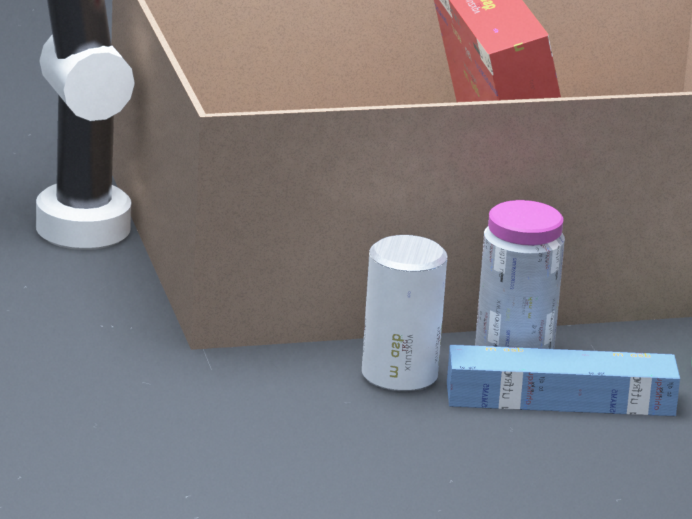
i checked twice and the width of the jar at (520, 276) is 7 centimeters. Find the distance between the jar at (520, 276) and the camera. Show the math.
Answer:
True span: about 7.0 cm (your figure)
Endpoints: (481, 271), (560, 278)
Apparent span = sqrt((560 - 481)^2 + (278 - 271)^2) = 79 px
Focal length: about 3120 px
Distance from the camera = focal length * true span / apparent span = 3120 * 7.0 / 79 = 276.5 cm
